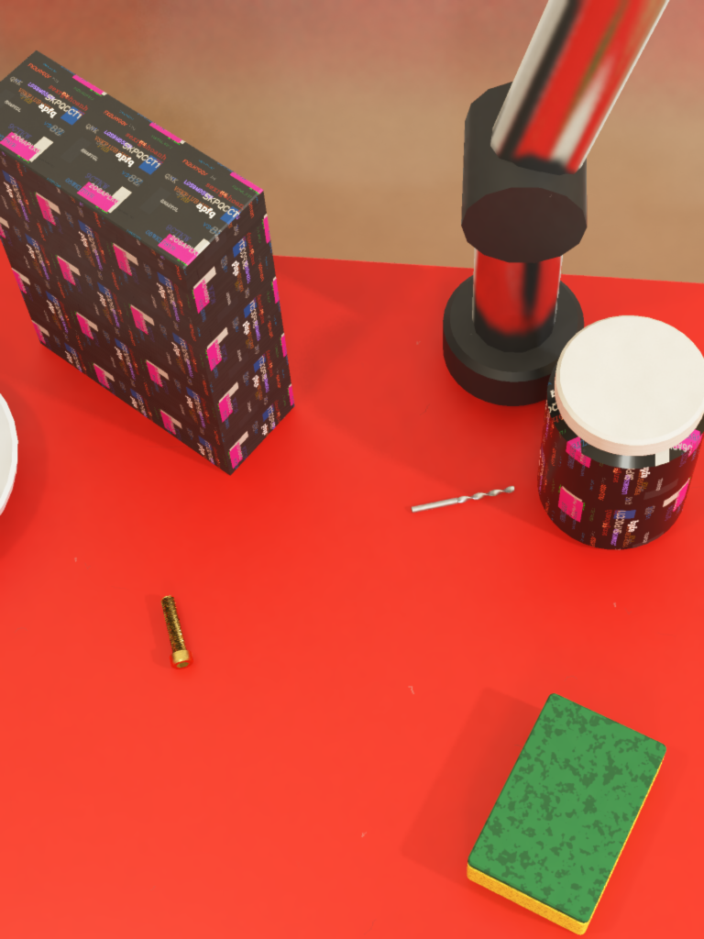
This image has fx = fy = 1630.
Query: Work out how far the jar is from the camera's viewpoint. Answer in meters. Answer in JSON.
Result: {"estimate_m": 0.813}
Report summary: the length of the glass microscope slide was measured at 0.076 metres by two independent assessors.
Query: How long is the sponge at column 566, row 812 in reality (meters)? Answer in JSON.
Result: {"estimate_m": 0.104}
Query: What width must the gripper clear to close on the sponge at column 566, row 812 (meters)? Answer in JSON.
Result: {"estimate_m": 0.066}
